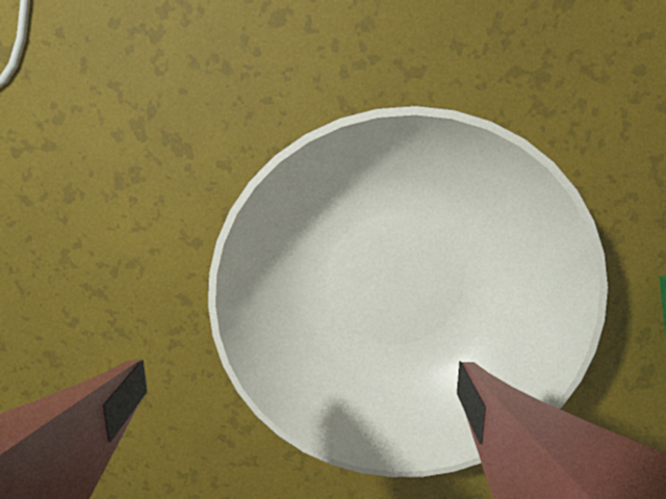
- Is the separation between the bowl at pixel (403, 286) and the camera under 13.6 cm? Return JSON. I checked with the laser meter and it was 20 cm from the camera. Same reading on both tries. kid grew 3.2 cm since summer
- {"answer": false}
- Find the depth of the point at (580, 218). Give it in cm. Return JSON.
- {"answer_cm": 15.4}
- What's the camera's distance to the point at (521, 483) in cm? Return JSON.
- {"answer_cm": 7.5}
